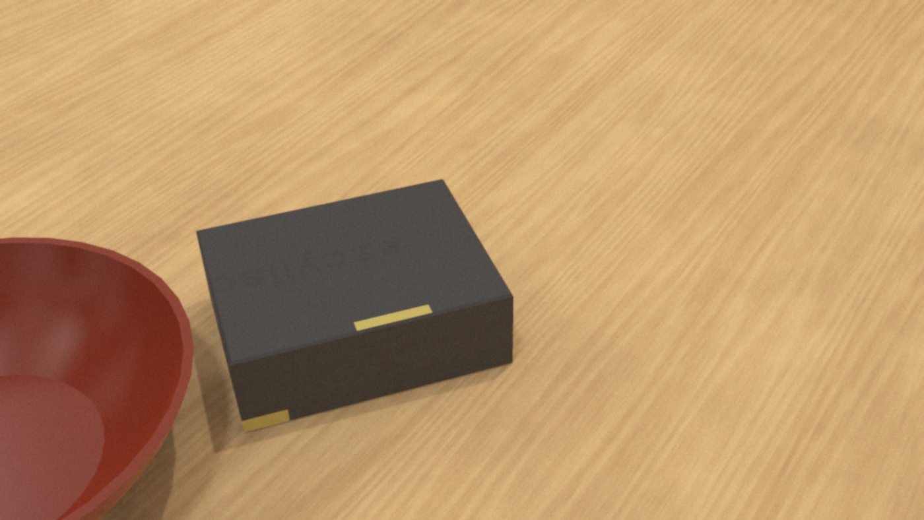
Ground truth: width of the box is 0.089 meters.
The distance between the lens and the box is 0.332 meters.
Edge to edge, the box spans 0.089 meters.
